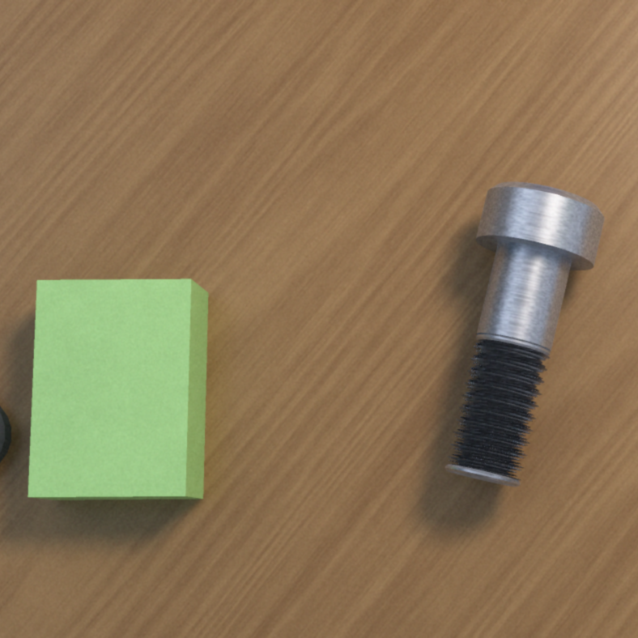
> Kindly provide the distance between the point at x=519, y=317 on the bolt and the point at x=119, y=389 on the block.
around 0.101 metres
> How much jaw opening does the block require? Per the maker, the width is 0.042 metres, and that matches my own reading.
0.042 metres
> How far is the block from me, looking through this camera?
around 0.381 metres
